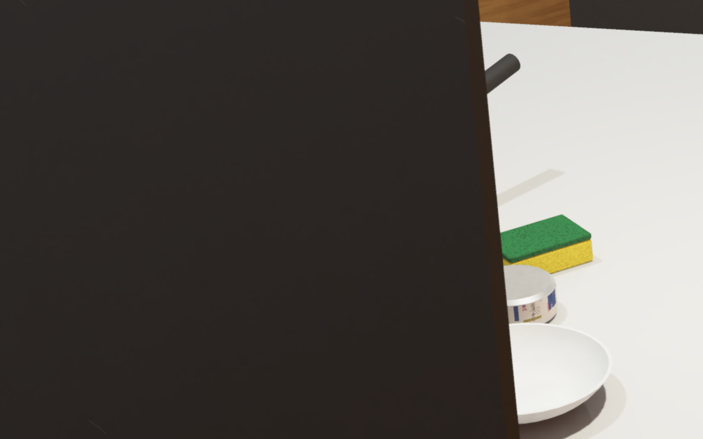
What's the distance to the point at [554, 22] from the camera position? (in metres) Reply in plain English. Seen from the camera, the point at [554, 22] lies at a depth of 5.43 m.
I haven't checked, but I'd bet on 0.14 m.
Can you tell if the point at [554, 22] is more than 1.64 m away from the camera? Yes
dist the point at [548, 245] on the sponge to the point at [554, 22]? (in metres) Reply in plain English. Between the point at [548, 245] on the sponge and the point at [554, 22], the distance is 3.34 m.
